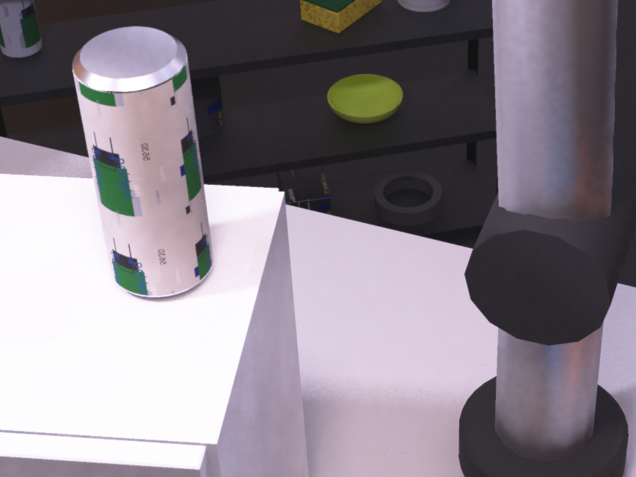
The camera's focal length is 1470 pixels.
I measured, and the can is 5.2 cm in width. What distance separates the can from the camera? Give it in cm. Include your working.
Actual size ≈ 5.2 cm (given)
Endpoints: (91, 172), (199, 152)
Size in the image = √((199 − 91)² + (172 − 152)²) = 110 px
Distance from the camera = focal length × actual size ÷ size in the image = 1470 × 5.2 ÷ 110 = 69.5 cm
